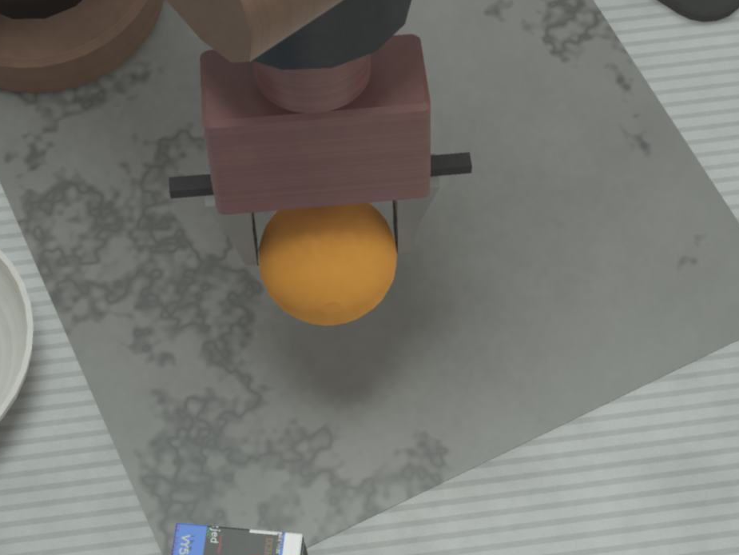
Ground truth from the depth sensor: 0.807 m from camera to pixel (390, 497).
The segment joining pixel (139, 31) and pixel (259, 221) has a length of 0.137 m.
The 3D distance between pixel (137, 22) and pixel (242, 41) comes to 0.381 m.
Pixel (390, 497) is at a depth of 0.807 m.
